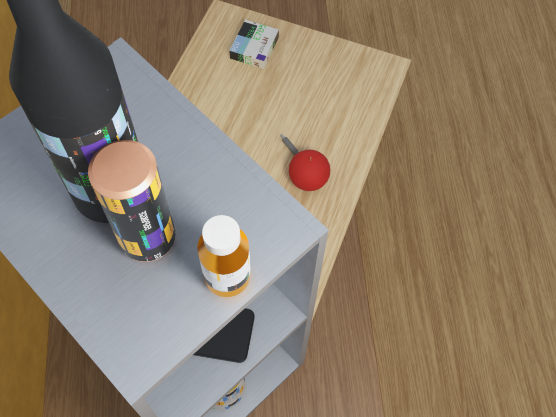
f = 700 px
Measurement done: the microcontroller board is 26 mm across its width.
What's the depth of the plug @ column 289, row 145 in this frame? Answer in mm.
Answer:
about 1286 mm
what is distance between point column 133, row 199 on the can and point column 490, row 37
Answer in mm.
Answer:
about 1934 mm
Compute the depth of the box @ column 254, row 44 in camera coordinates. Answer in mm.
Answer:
about 1371 mm
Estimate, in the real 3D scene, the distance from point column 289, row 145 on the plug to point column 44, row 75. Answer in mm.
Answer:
about 822 mm
